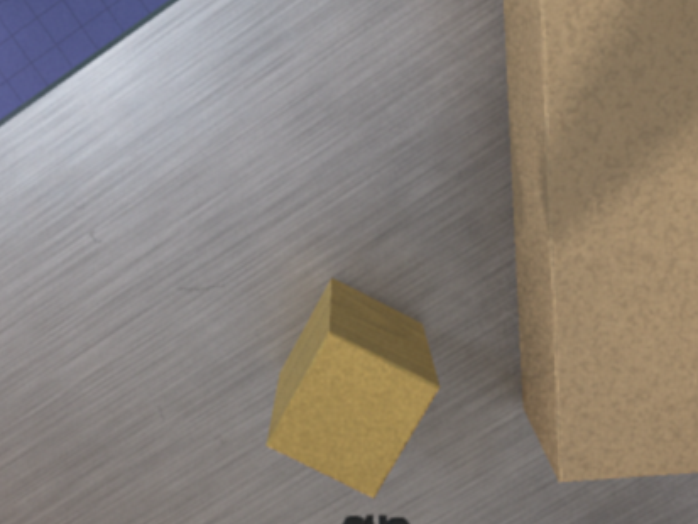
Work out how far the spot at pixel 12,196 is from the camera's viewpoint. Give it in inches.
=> Around 9.5 in.
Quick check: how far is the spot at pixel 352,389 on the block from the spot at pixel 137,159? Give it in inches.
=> Somewhere around 3.6 in.
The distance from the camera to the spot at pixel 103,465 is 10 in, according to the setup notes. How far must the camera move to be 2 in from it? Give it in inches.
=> Going by the figure you gave, it's 8 in.
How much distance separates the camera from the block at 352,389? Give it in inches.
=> It's 7.8 in away.
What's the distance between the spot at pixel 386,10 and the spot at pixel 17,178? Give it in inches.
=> 4.4 in
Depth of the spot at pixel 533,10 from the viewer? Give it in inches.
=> 7.4 in from the camera.
